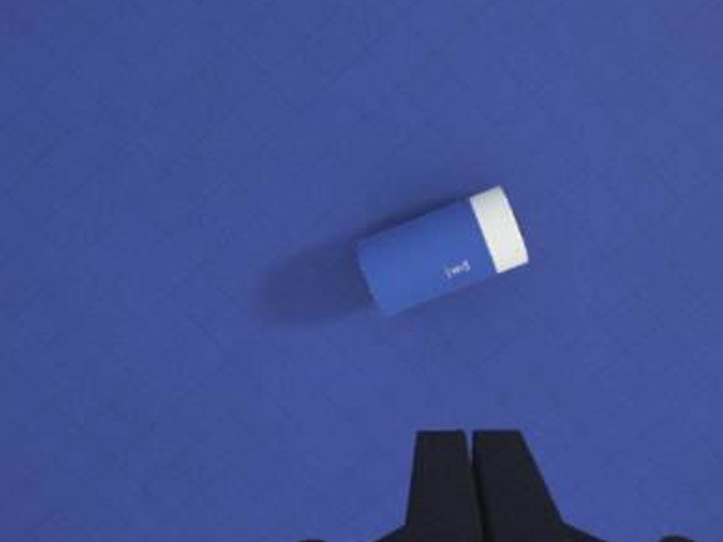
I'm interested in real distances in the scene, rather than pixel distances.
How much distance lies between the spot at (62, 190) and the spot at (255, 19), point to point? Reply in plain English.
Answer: That's roughly 8.6 cm.
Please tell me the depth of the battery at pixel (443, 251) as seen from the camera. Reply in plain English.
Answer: It's roughly 26.6 cm from the lens.
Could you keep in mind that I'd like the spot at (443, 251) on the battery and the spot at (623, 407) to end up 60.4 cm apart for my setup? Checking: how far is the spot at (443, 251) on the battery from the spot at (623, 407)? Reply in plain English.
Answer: About 9.6 cm apart.
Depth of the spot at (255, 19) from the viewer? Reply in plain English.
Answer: The camera is 27.6 cm from the spot at (255, 19).
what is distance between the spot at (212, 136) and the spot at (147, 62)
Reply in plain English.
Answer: It's about 3 cm.
